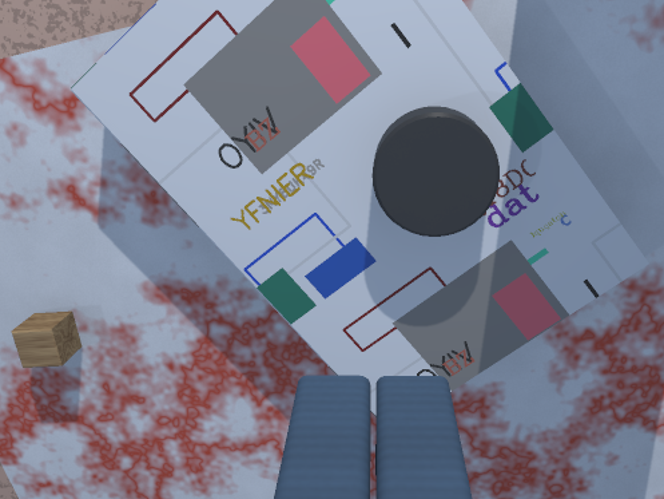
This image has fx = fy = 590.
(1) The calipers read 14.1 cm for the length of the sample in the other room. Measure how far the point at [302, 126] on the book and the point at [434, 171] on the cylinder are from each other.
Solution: 5.6 cm.
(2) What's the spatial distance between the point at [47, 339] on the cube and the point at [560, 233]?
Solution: 23.7 cm.
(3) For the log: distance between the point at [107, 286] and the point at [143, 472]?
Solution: 11.2 cm.
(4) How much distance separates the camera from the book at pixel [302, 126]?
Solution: 22.6 cm.
